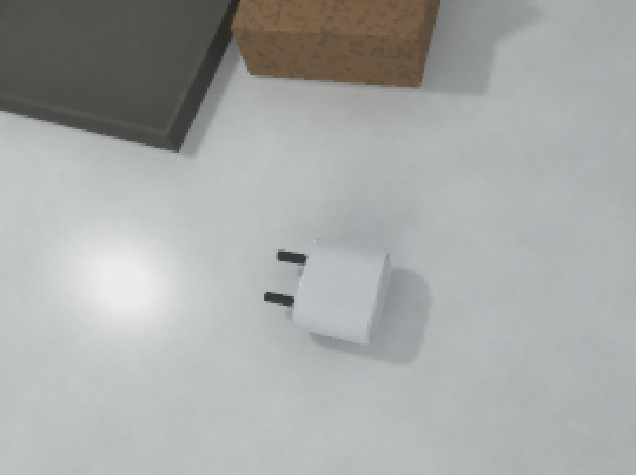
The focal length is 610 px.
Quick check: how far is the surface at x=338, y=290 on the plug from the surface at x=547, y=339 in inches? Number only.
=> 3.2
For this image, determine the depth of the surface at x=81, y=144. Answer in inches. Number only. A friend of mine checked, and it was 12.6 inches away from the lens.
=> 12.6
